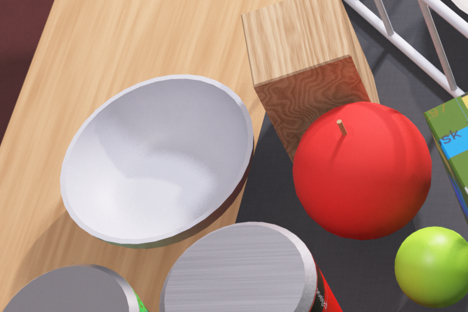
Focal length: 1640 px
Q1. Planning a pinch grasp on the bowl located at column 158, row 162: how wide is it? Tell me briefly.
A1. roughly 4.4 in

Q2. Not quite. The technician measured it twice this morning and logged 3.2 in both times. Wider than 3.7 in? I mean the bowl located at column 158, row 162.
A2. No.

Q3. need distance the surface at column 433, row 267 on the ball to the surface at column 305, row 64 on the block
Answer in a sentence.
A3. I get 3.6 in.

